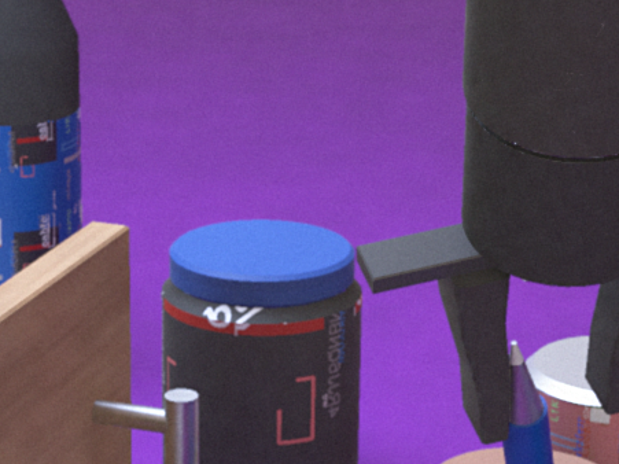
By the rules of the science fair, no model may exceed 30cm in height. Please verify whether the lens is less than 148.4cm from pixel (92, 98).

No.

